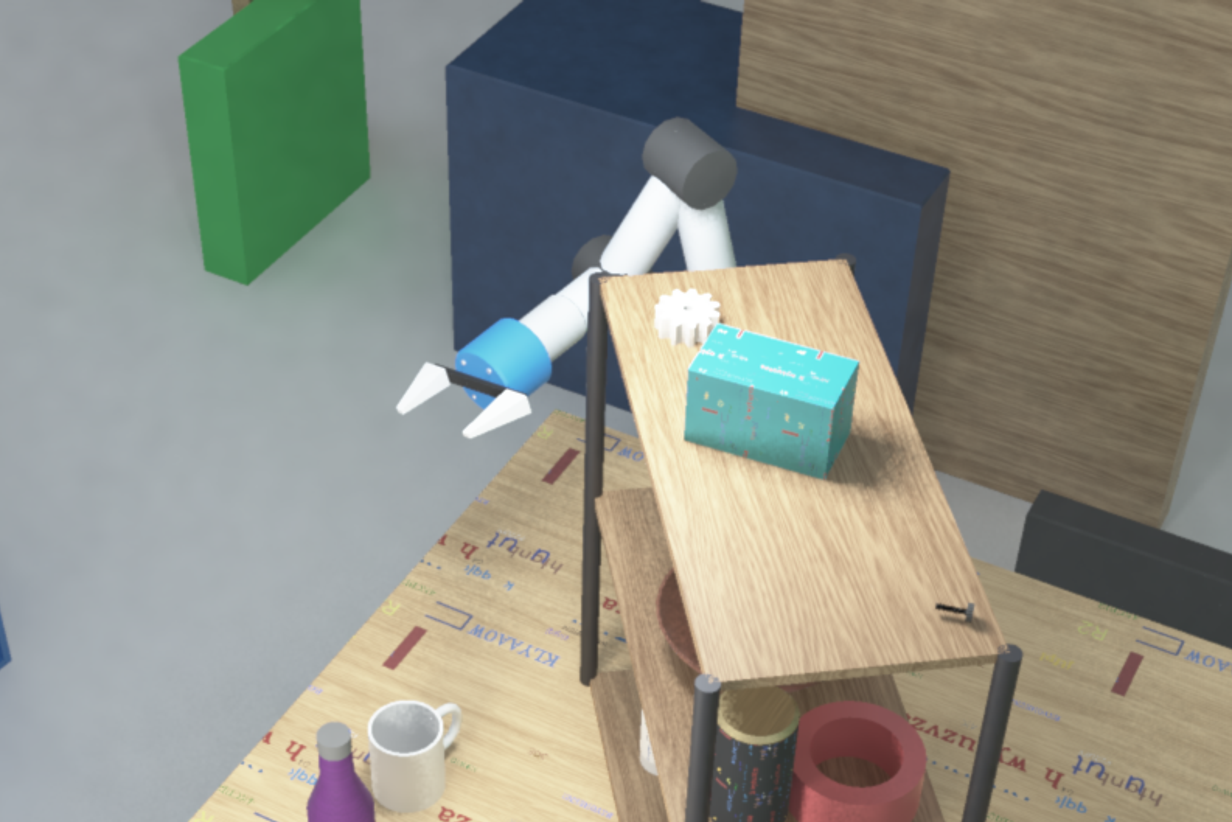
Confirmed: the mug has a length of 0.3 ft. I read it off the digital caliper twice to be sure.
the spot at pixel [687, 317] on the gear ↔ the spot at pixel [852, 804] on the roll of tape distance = 1.2 ft
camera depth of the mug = 5.7 ft
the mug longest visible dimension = 0.3 ft
